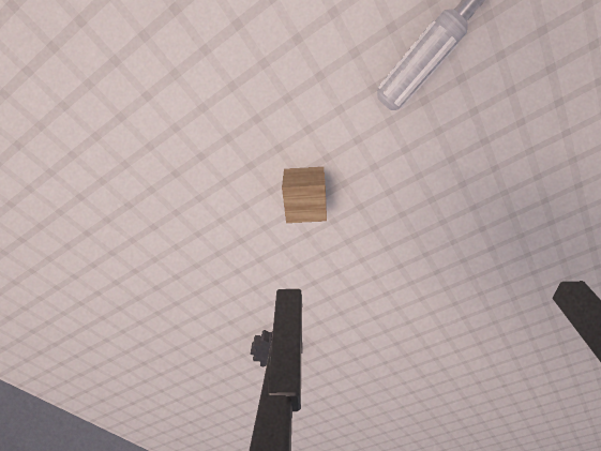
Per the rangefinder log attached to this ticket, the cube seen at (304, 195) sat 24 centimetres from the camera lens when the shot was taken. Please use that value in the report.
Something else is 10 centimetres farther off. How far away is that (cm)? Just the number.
34
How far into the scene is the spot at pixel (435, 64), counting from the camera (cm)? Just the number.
20.1
